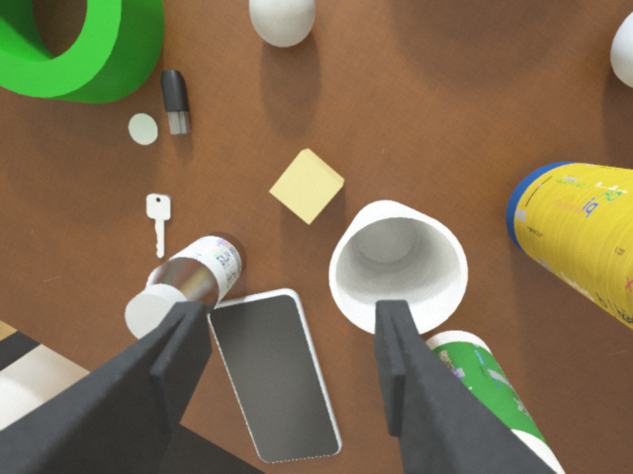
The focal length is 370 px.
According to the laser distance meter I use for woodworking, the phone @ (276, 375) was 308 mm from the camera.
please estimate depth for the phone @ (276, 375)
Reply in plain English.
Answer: The phone @ (276, 375) sits 308 mm from the camera.
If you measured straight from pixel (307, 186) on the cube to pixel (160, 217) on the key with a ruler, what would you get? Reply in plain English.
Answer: A string stretched from pixel (307, 186) on the cube to pixel (160, 217) on the key would measure 126 mm.
